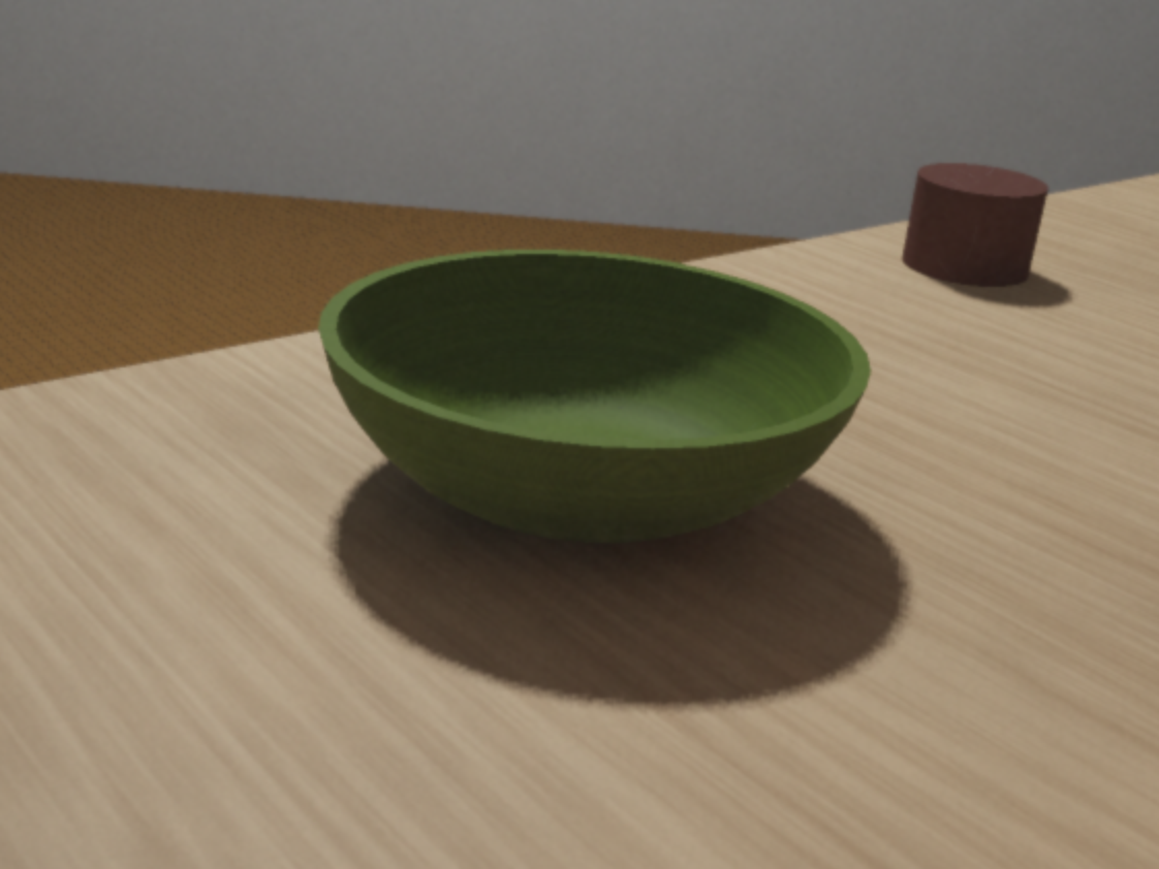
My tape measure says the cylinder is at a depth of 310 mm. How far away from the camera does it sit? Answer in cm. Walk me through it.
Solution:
Depth = 31.0 cm (given)
Answer: 31.0 cm
